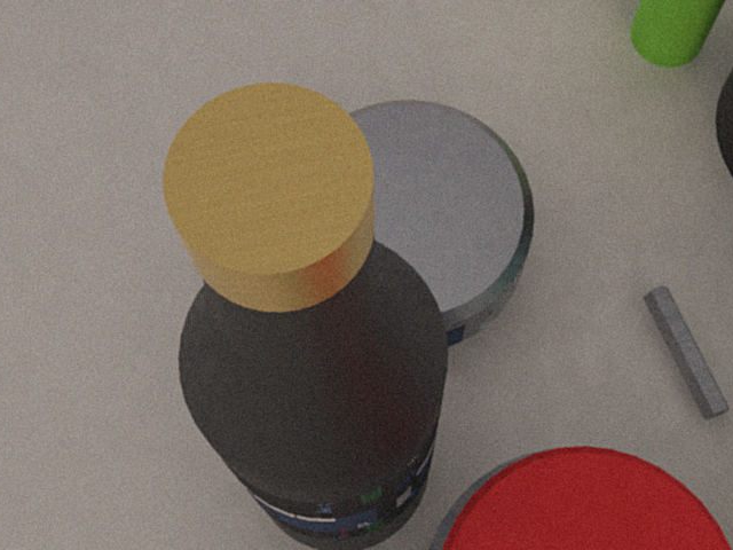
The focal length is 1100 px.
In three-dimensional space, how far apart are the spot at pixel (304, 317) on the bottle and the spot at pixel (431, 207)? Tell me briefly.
Just about 19.8 cm.

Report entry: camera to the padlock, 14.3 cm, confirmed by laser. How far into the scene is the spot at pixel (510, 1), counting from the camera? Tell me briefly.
About 43.5 cm.

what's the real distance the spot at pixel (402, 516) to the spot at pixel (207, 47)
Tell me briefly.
It comes to 20.1 cm.

